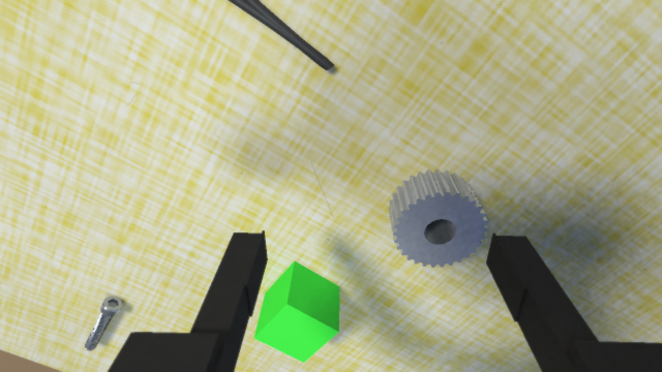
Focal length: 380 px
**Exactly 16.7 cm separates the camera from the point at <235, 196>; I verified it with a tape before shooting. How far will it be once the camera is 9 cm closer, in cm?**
7.7

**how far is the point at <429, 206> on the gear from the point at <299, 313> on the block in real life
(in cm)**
7.1

